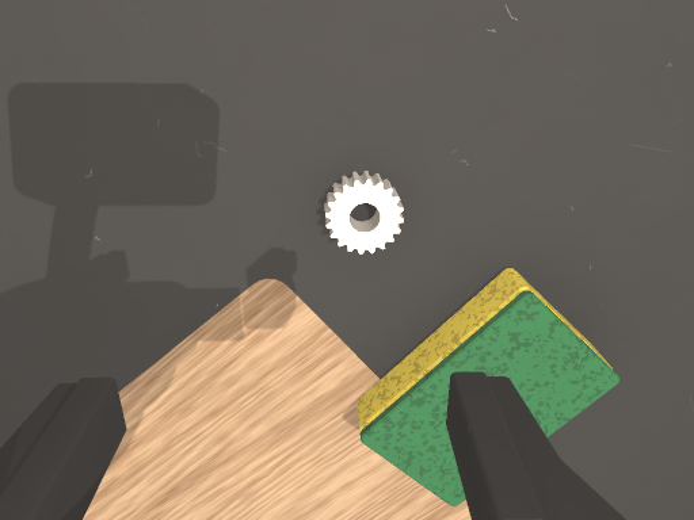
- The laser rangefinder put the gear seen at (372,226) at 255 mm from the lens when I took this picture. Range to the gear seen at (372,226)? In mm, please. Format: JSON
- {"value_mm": 255}
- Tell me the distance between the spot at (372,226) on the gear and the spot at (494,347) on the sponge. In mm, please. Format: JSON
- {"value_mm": 82}
